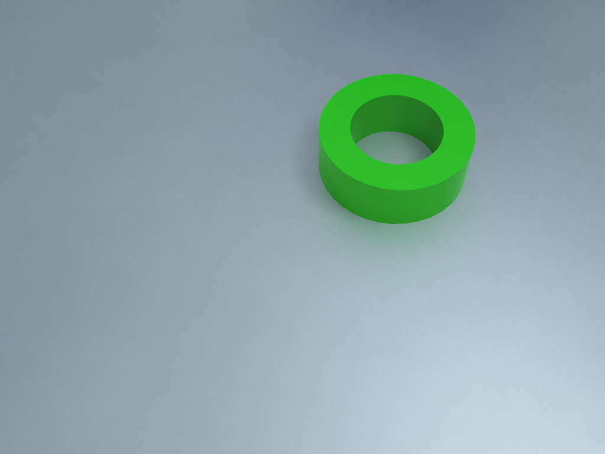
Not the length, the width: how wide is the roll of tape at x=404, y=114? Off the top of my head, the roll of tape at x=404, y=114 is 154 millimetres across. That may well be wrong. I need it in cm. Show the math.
Distance ≈ 23.2 cm
Edge pixels: (319, 148), (473, 148)
Size in pixels = 473 − 319 = 154 px
Focal length ≈ 690 px
Actual size = distance × size in pixels ÷ focal length = 23.2 × 154 ÷ 690 = 5.2 cm
